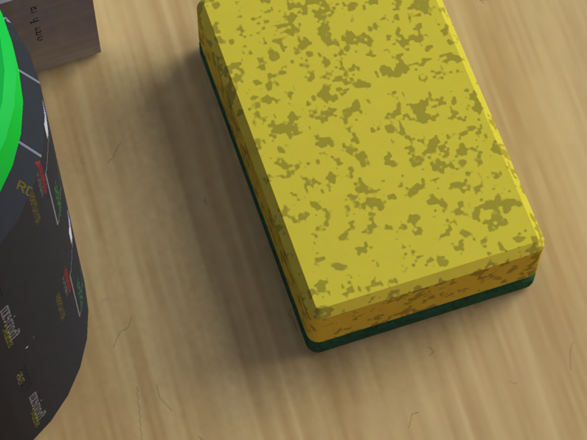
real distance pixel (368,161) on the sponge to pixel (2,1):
9.9 cm
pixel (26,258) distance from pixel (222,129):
12.4 cm
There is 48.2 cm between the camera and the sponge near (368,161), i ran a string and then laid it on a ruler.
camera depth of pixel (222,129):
51.3 cm
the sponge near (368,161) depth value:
48.2 cm
